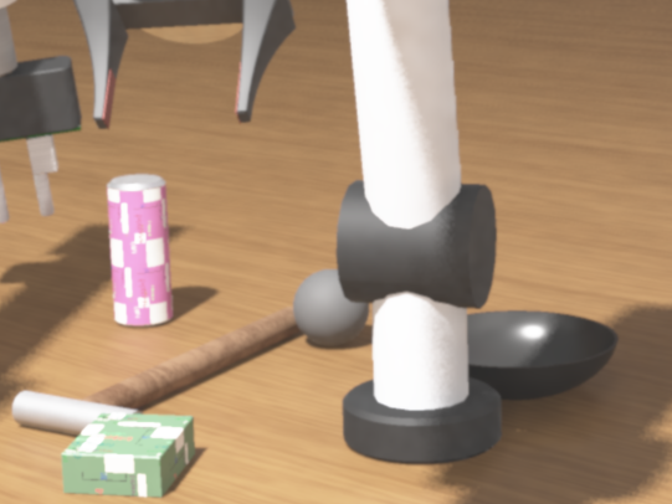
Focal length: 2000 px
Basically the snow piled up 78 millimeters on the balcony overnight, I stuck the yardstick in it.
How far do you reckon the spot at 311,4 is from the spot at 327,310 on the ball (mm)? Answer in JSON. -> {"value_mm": 2551}
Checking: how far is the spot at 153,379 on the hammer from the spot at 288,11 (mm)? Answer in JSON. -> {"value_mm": 633}
